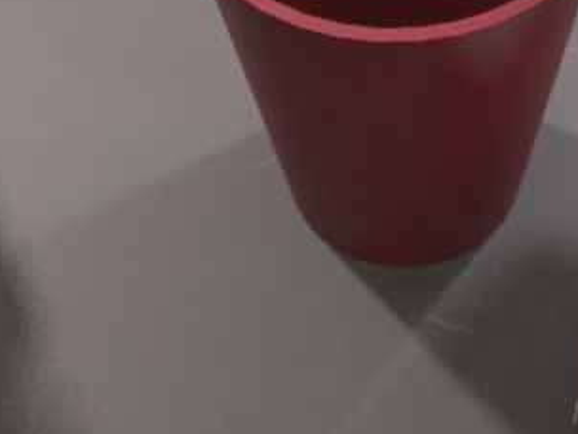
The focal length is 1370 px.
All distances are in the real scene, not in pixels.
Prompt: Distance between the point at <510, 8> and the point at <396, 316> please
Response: around 10 centimetres

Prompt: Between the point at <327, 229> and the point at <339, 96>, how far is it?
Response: around 6.8 centimetres

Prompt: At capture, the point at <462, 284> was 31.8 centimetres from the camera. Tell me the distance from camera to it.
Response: 31.8 centimetres

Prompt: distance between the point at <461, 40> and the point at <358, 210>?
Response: around 7.1 centimetres

